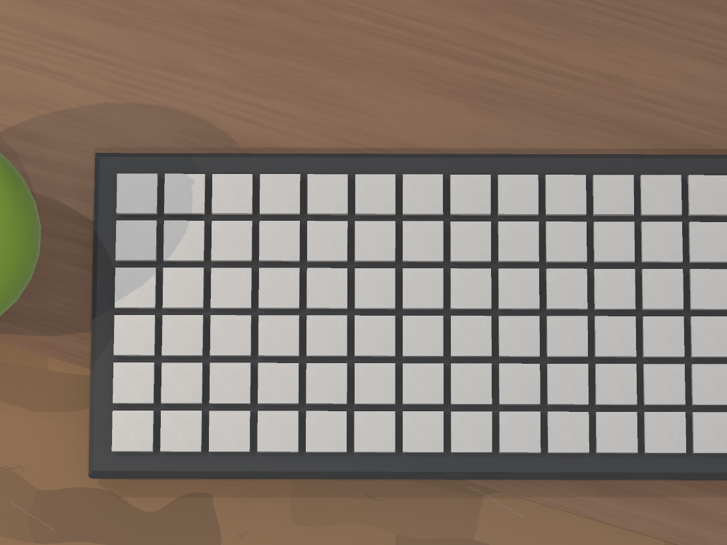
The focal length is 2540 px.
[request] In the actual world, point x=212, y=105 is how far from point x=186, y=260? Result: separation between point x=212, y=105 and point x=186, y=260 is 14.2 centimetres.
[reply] 14.2 centimetres.
